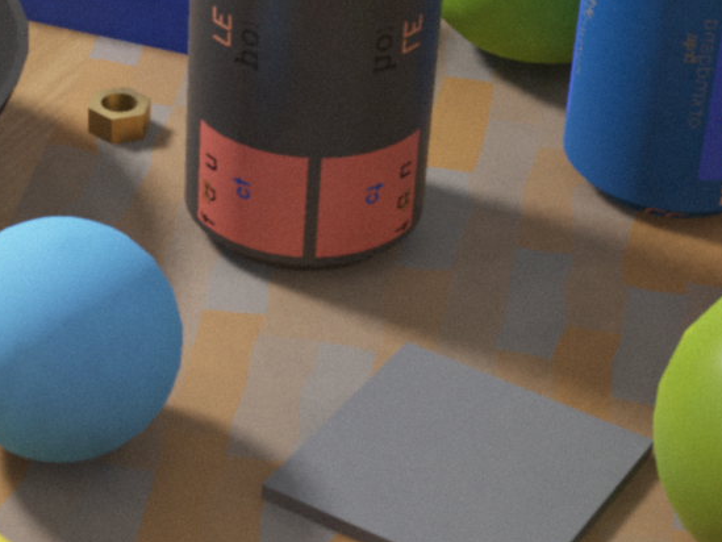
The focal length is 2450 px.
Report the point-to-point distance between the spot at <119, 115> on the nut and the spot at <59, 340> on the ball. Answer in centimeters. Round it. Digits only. 16
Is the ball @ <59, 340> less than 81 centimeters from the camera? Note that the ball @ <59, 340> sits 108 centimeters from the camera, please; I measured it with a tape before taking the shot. no
